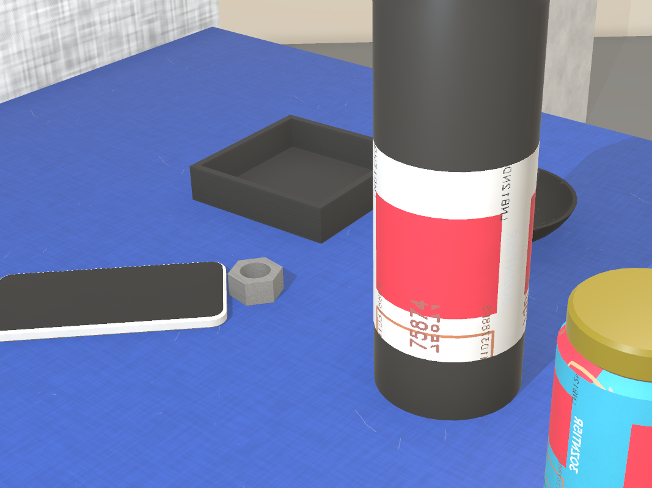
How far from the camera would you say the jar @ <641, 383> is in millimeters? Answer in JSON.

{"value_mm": 433}

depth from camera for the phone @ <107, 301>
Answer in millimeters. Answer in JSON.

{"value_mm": 735}

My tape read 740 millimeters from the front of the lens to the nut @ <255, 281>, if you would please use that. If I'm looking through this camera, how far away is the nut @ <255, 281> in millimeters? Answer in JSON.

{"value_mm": 740}

